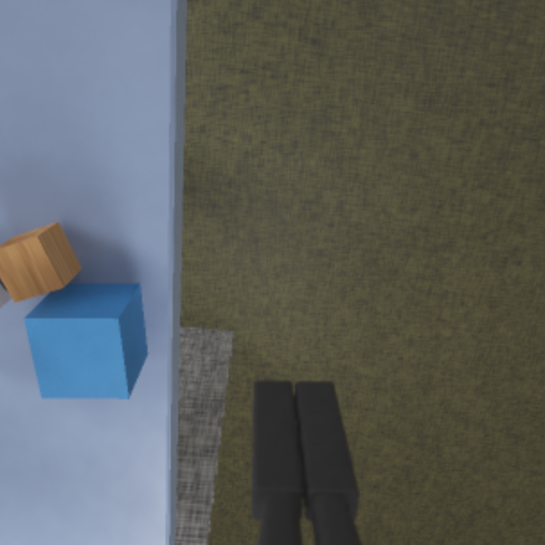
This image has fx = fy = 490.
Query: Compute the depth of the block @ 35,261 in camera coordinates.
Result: Approx. 19.9 cm.
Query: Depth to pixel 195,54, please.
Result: Approx. 97.5 cm.
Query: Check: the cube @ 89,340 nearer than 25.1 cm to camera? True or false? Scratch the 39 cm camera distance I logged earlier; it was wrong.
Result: True.
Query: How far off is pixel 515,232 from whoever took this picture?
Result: Approx. 111.2 cm.
